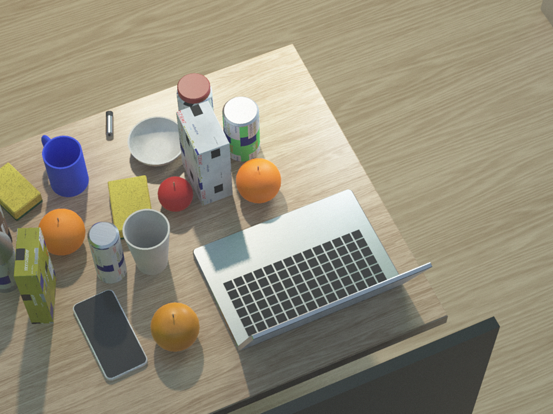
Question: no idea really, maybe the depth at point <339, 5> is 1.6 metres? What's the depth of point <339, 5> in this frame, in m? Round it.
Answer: 3.5 metres.

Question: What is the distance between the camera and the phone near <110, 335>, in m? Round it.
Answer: 2.2 metres.

